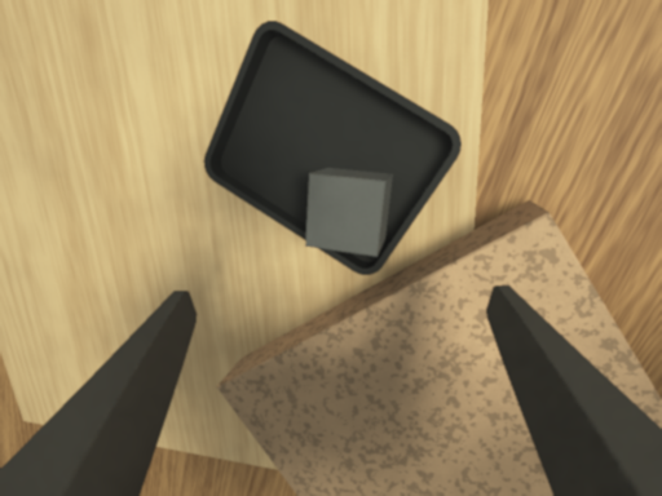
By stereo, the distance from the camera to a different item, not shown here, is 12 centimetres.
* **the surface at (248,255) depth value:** 21.5 centimetres
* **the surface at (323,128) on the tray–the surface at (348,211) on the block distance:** 5.1 centimetres
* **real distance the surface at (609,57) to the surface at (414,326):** 13.7 centimetres
